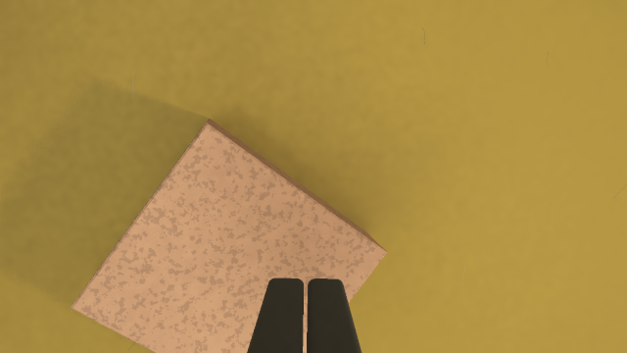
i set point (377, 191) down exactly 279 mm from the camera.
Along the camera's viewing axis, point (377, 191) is 279 mm out.
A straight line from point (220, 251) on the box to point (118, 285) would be 53 mm long.
